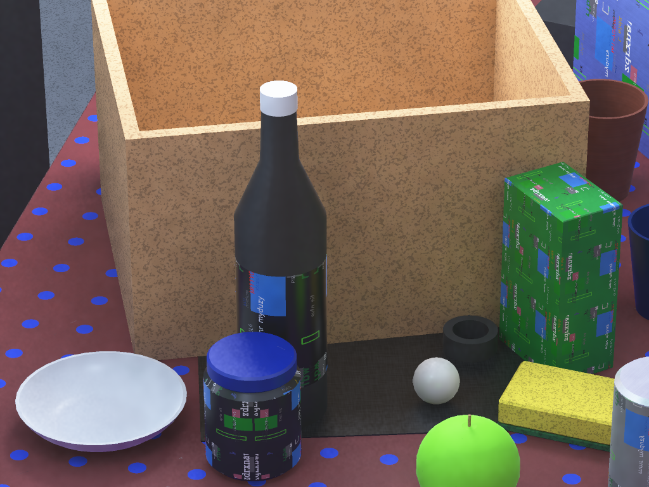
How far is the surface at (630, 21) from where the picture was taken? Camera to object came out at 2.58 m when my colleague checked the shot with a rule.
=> The range from the camera to the surface at (630, 21) is 2.58 m.
